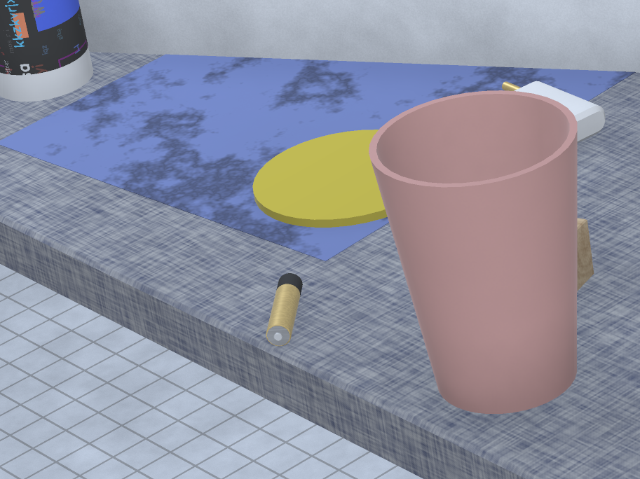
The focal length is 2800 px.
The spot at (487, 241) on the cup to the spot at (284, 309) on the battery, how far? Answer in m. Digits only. 0.151
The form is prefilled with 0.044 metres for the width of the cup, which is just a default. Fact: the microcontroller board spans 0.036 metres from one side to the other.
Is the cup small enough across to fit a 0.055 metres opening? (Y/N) N
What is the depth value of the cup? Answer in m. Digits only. 1.05
